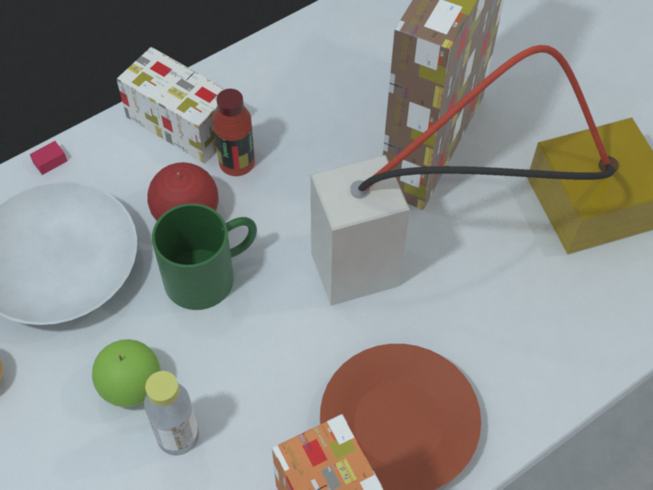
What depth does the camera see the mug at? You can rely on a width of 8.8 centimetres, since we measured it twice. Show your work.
True span ~ 8.8 cm (as stated)
Opposite edges: (153, 245), (232, 267)
Span in pixels = sqrt((232 - 153)**2 + (267 - 245)**2) = 82 px
Focal length ~ 1000 px
Distance = focal length * true span / span in pixels = 1000 * 8.8 / 82 = 107.3 cm
